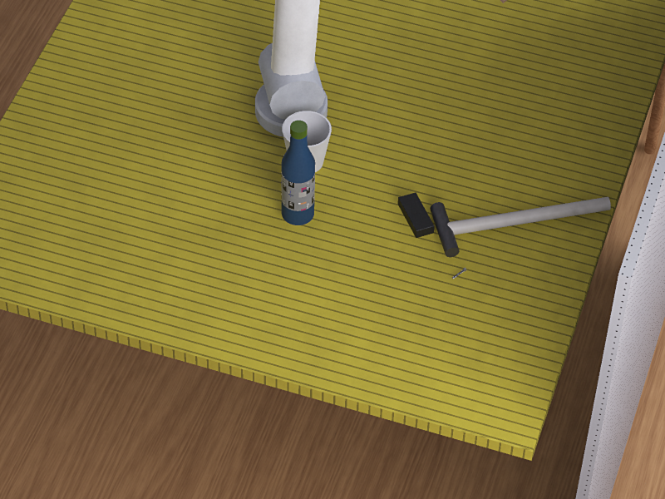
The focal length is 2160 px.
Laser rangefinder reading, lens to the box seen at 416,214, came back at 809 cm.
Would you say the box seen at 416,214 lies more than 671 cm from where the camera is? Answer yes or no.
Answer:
Yes
